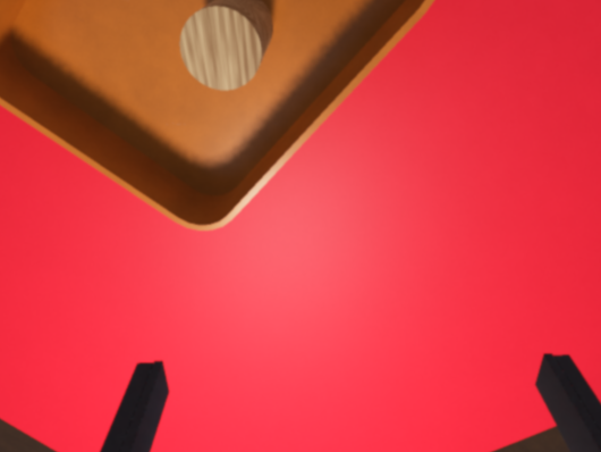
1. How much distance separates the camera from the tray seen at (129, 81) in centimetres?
34.3 cm.
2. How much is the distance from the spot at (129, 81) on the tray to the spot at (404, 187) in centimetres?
22.2 cm.
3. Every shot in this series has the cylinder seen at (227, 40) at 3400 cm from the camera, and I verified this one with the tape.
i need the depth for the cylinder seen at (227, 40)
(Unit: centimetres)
Roughly 25.5 cm. The 3400 cm figure must have the wrong number or unit.
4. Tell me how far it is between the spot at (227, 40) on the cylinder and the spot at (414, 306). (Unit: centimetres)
30.1 cm.
